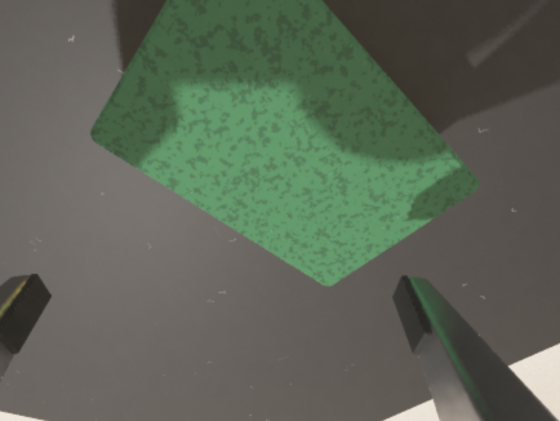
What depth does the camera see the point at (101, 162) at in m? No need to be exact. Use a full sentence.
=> Measured from the camera, the point at (101, 162) is 0.12 meters away.
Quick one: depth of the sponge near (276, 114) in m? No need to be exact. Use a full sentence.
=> The distance between the lens and the sponge near (276, 114) is 0.08 meters.
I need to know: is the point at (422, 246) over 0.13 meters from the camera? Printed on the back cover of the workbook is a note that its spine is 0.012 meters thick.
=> Yes
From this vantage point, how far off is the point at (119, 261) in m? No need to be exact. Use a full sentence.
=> The camera sees the point at (119, 261) at a depth of 0.16 meters.
